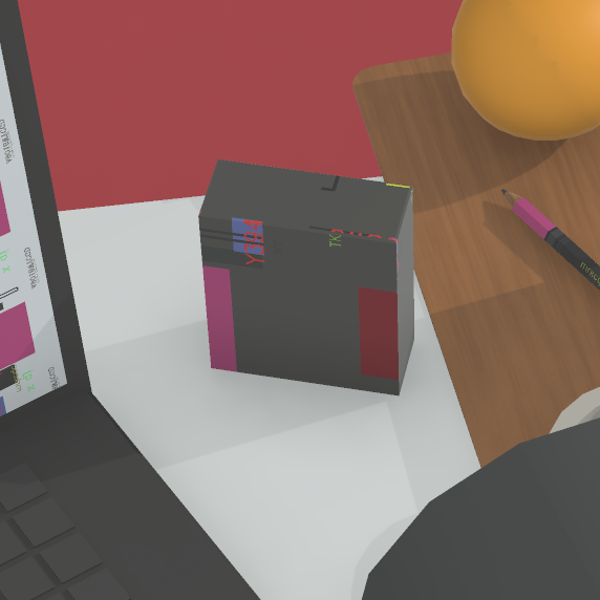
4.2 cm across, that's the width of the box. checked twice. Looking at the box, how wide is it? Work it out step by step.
Actual span: about 4.2 cm (given)
There's nothing to calculate: the width is 4.2 cm.
